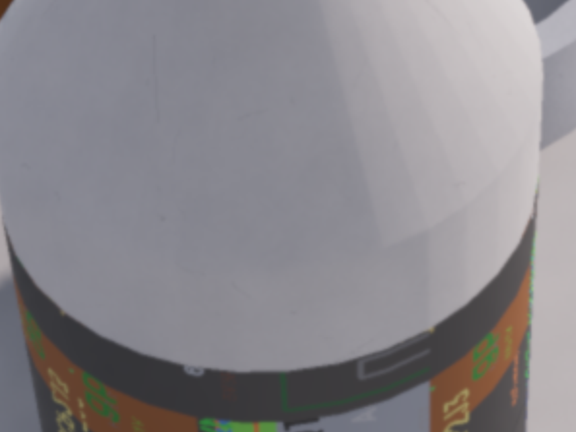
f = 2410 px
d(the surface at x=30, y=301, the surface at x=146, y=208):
3.6 centimetres.
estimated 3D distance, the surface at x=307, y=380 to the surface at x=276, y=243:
2.3 centimetres.
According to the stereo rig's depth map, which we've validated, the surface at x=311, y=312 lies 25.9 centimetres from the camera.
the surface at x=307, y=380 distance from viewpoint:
26.7 centimetres.
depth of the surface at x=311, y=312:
25.9 centimetres.
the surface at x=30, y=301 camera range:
28.2 centimetres.
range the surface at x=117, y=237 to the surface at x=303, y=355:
2.5 centimetres.
